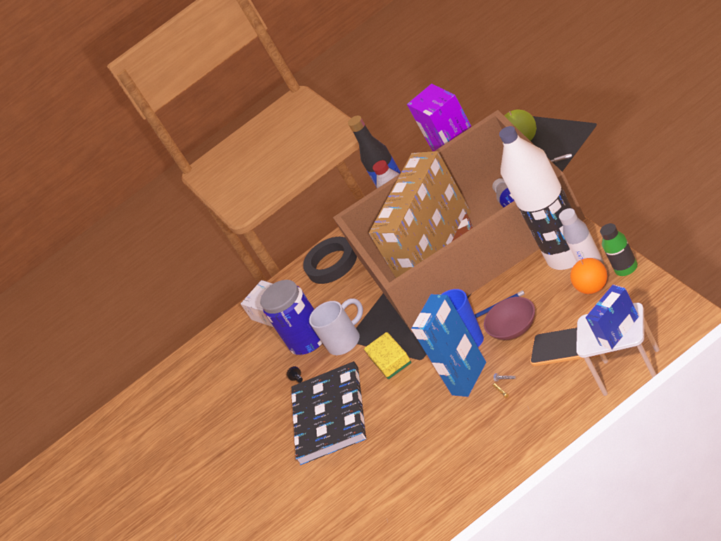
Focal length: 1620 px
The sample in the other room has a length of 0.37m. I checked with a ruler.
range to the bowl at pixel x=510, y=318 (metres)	3
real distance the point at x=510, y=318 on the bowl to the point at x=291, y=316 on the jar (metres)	0.43
